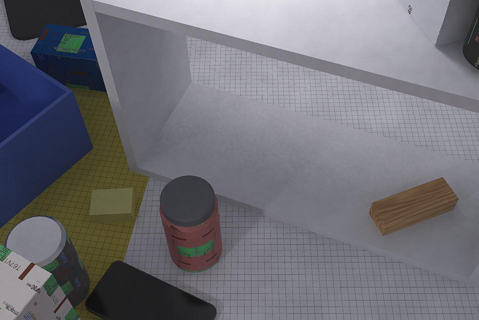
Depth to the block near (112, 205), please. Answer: About 775 mm.
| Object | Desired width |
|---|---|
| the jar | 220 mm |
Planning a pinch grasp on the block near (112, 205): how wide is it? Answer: About 58 mm.
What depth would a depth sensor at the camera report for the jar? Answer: About 643 mm.
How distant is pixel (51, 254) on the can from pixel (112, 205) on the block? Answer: About 162 mm.
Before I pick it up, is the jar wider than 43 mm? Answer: Yes.
